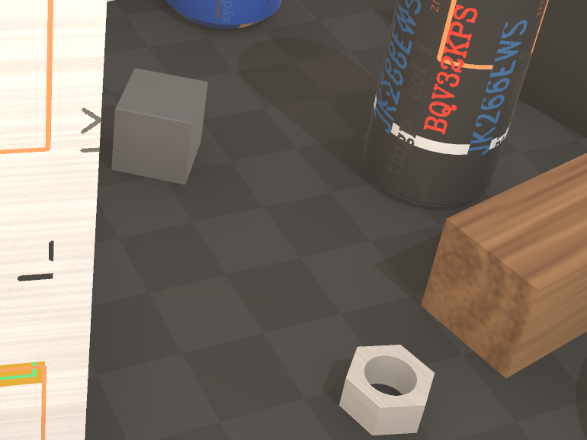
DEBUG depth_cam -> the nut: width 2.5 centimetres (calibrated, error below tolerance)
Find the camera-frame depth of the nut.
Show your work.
Physical size ~ 2.5 cm (given)
Opposite edges: (346, 378), (426, 401)
Apparent size = sqrt((426 - 346)**2 + (401 - 378)**2) = 83 px
Focal length ~ 1150 px
Distance from the camera = focal length * physical size / apparent size = 1150 * 2.5 / 83 = 34.6 cm
